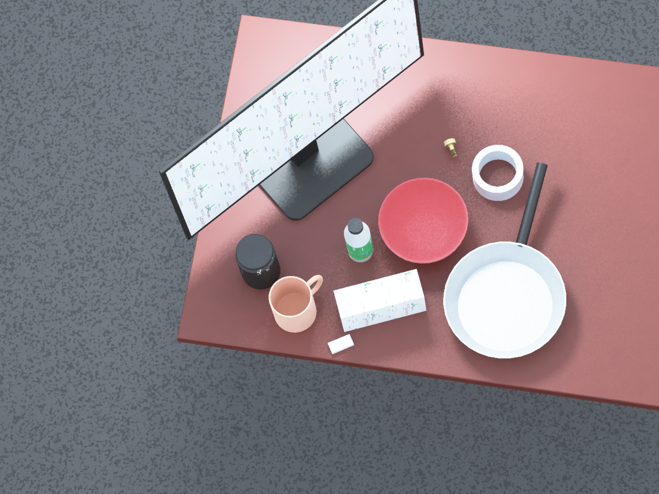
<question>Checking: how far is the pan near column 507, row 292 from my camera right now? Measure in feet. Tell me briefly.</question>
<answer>Close to 16.7 ft.</answer>
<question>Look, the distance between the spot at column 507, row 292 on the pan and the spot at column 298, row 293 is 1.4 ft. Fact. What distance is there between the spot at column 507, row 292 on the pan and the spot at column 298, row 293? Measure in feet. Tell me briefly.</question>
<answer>1.4 ft</answer>
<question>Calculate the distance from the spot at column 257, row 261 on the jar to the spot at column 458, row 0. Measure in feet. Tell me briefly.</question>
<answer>It comes to 4.3 ft.</answer>
